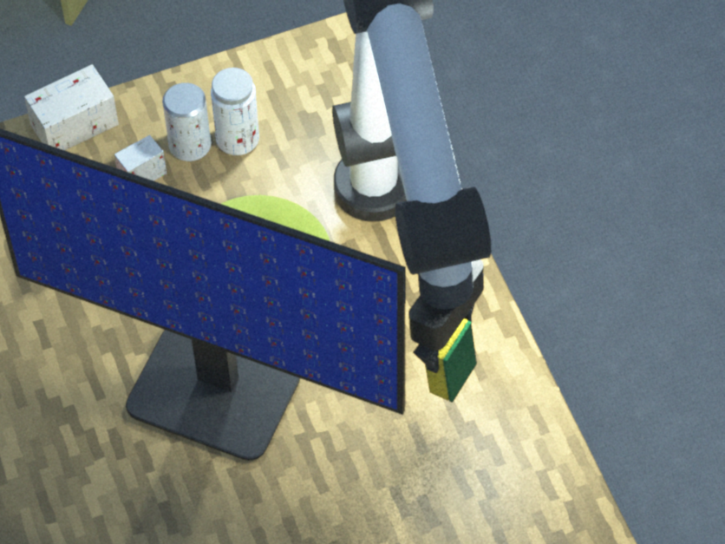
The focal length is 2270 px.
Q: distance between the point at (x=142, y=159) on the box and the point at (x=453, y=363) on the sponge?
Approximately 66 centimetres.
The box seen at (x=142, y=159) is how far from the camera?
346 centimetres from the camera.
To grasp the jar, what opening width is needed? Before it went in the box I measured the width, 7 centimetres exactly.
7 centimetres wide.
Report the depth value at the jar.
It's 365 centimetres away.
